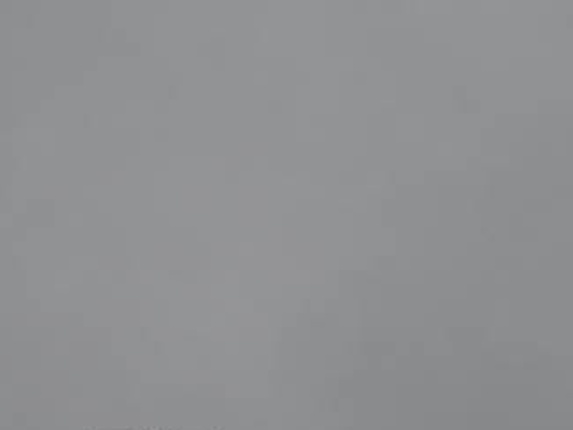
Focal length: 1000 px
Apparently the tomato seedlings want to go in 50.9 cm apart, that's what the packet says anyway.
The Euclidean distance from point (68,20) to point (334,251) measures 7.8 cm.
